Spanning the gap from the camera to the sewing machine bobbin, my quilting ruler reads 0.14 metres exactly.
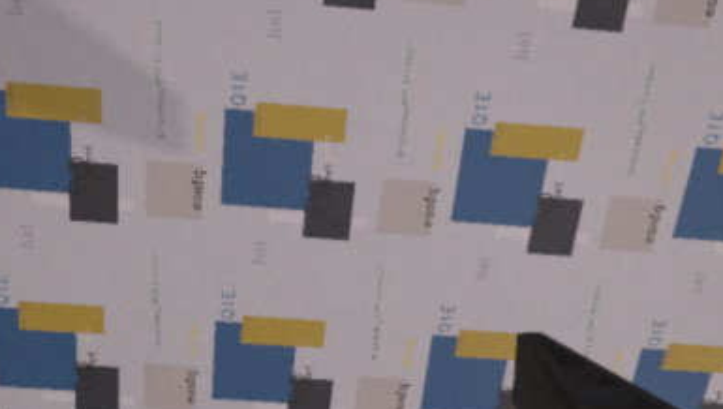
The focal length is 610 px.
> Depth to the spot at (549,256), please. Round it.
0.15 metres
